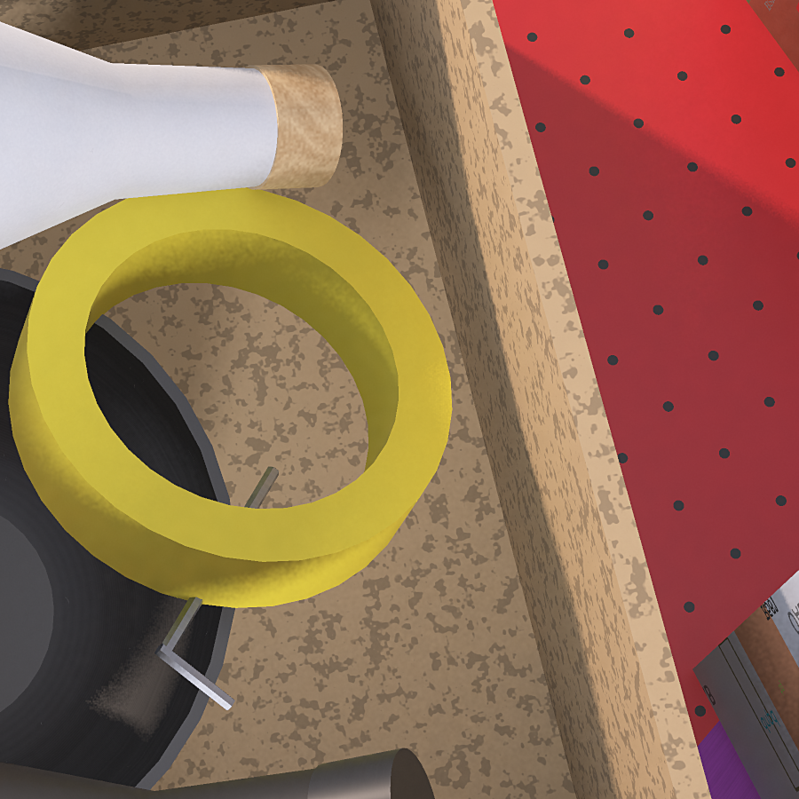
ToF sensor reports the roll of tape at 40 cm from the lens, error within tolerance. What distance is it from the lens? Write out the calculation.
Distance from the camera = 40.0 cm (your figure)
Answer: 40.0 cm
